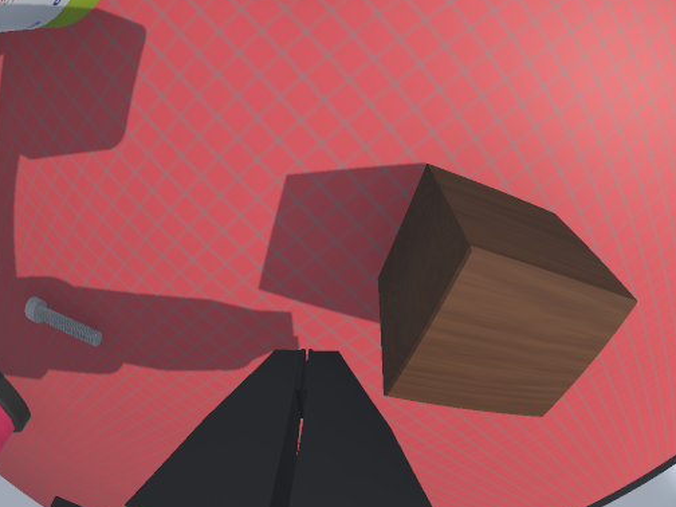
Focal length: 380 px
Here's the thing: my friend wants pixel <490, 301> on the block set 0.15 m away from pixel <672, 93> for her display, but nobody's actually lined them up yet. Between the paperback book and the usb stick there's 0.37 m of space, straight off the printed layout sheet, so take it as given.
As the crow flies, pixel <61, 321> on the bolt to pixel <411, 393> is 0.17 m.
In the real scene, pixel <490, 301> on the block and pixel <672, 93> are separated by 0.11 m, point to point.
